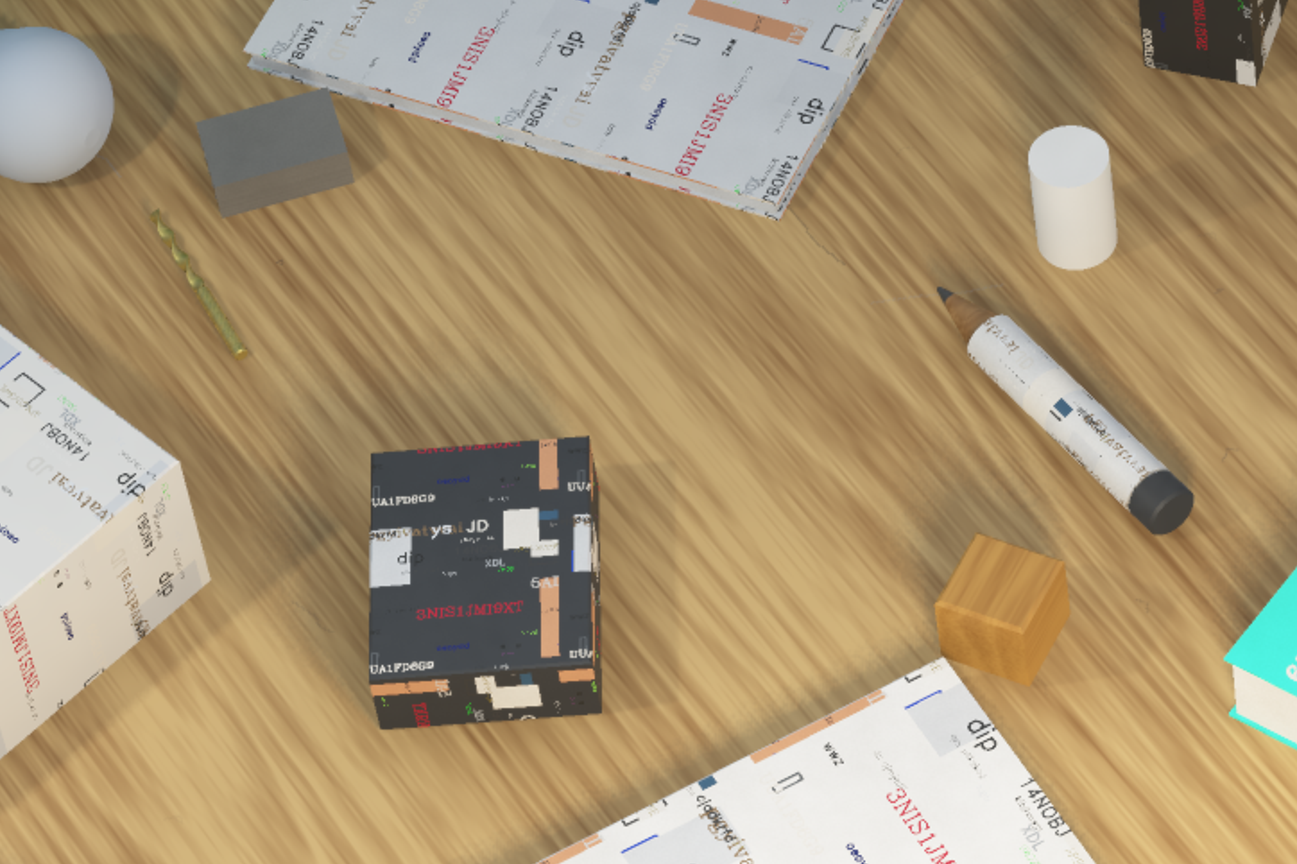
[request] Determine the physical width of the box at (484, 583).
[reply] 0.07 metres
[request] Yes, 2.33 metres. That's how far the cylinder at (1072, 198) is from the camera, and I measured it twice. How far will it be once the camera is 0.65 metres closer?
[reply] 1.68 metres
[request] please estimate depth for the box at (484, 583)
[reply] 2.28 metres
